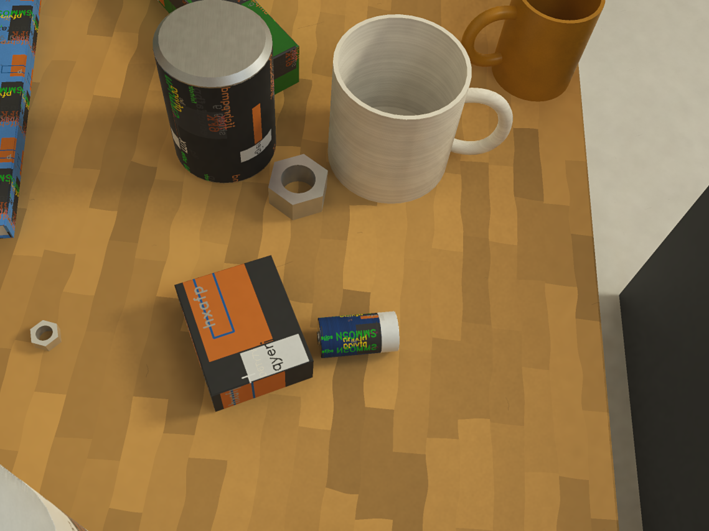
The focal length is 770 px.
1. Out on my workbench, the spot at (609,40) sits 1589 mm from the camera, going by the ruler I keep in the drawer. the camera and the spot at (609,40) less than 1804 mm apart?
Yes.
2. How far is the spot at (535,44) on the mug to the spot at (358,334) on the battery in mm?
261
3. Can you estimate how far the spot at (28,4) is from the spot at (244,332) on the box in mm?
338
